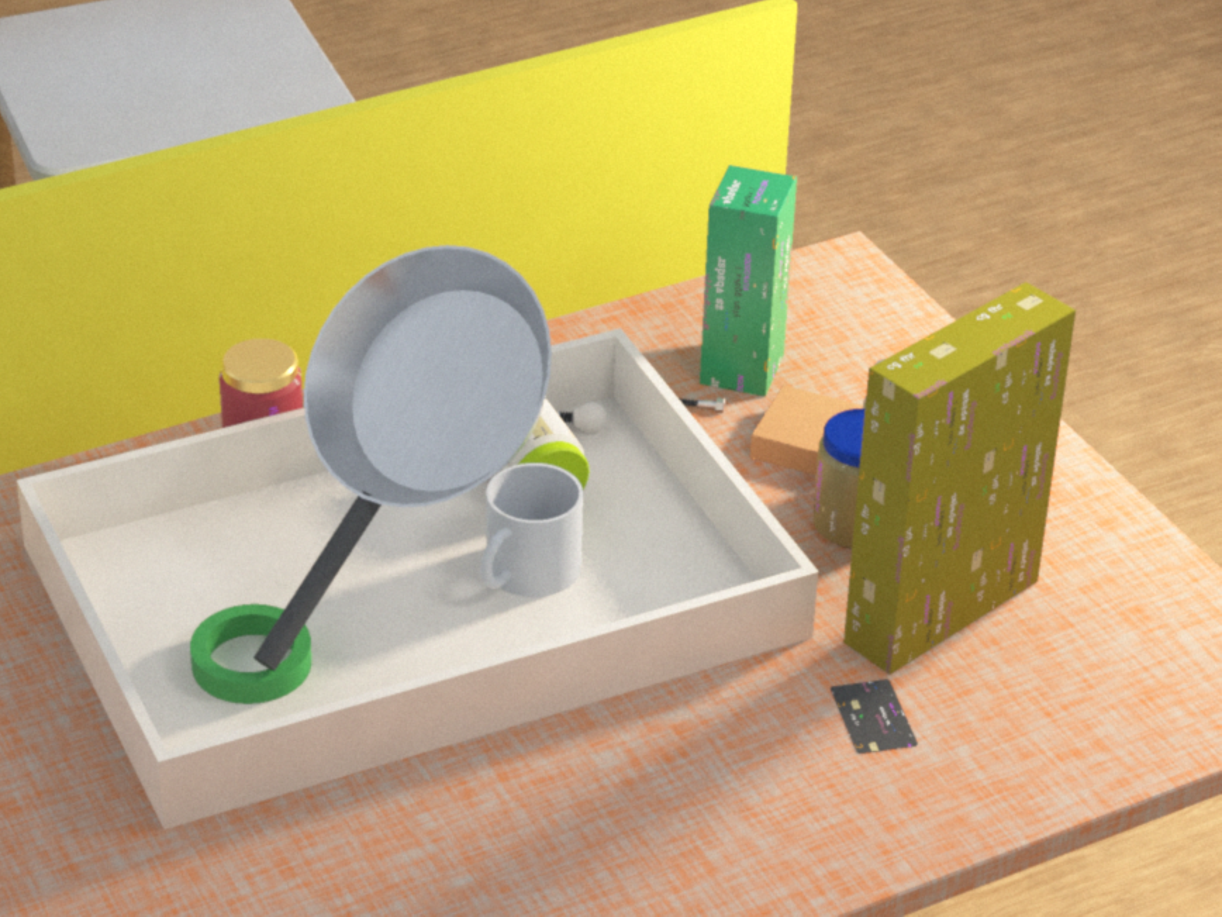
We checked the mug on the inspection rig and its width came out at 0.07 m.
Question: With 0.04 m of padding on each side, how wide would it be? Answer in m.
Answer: 0.15 m

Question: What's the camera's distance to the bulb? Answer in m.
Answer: approx. 2.47 m

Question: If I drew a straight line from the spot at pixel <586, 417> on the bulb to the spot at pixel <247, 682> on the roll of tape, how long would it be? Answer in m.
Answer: approx. 0.41 m

